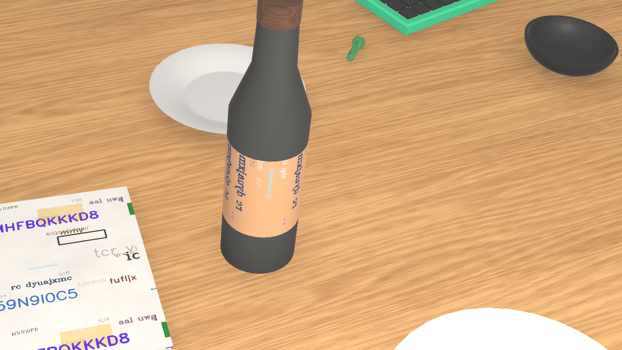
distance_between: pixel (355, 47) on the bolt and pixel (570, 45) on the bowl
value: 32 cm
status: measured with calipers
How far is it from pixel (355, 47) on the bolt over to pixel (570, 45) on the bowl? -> Straight line: 32 cm.
